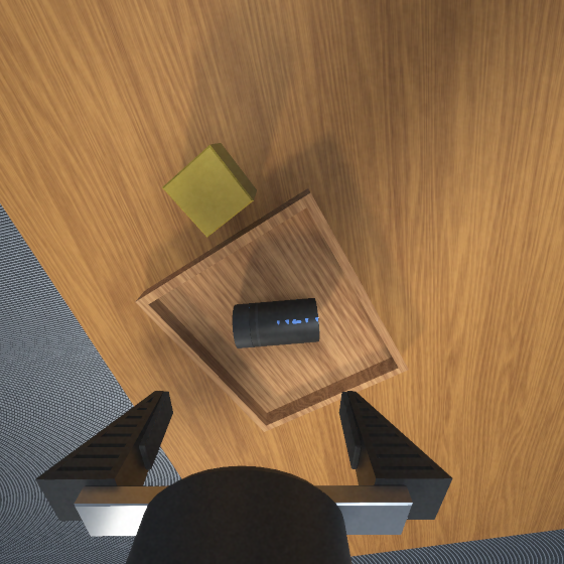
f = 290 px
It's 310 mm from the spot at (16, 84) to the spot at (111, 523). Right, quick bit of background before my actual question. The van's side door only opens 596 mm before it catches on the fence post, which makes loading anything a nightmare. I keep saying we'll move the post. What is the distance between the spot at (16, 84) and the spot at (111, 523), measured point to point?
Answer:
That's given as 310 mm.
